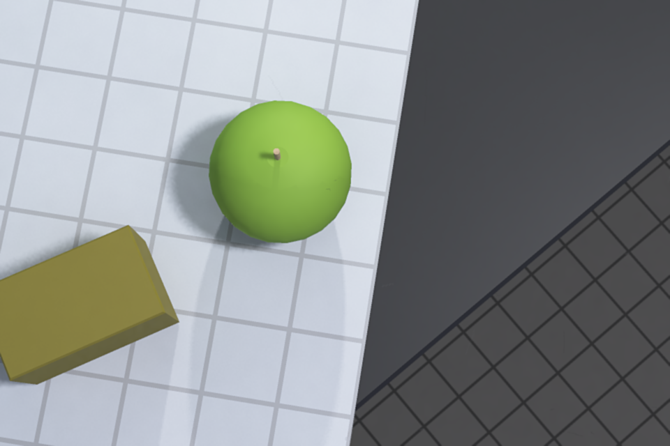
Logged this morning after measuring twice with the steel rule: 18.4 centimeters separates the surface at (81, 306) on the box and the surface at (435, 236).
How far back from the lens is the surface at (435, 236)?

around 61.2 centimeters

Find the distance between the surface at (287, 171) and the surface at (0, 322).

around 15.1 centimeters

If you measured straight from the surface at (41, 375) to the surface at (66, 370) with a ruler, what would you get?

around 2.2 centimeters

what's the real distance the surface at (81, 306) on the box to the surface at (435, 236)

18.4 centimeters

